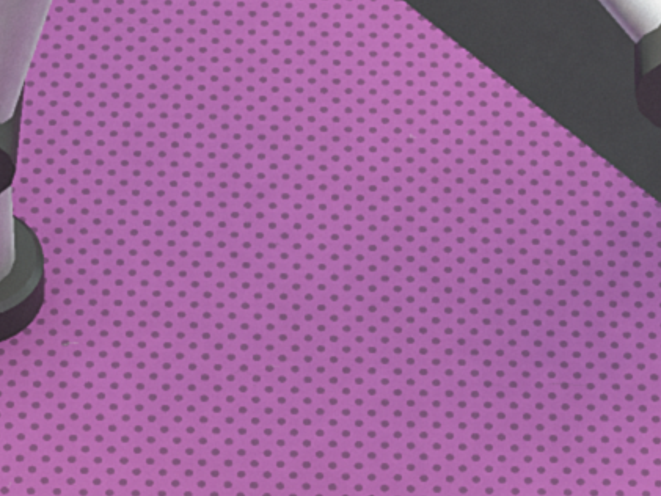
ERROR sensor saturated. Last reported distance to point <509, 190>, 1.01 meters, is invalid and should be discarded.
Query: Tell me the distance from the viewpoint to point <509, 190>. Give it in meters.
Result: Approximately 2.51 meters
